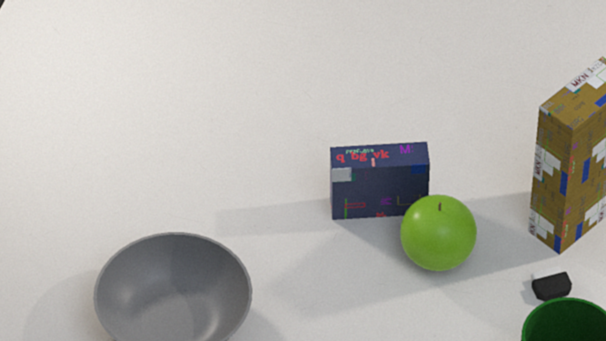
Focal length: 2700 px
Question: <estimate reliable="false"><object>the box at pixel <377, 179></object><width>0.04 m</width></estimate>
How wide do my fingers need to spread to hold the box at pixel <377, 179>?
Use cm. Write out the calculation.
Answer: Depth ≈ 253.6 cm
Edges: (330, 183), (428, 177)
Apparent size = sqrt((428 - 330)^2 + (183 - 177)^2) = 98 px
Physical size = depth * apparent size / focal length = 253.6 * 98 / 2700 = 9.2 cm
